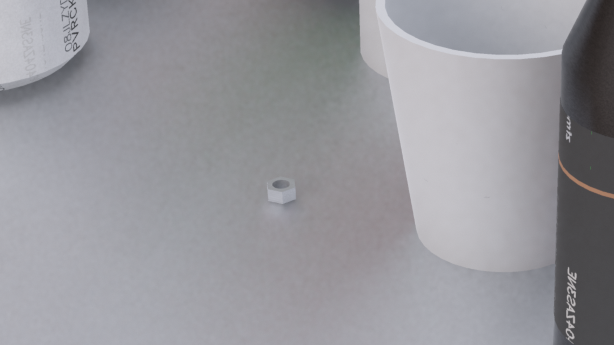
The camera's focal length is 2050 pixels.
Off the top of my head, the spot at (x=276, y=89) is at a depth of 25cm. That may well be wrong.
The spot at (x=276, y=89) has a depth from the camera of 79cm.
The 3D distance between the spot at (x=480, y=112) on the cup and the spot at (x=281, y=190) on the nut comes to 10cm.
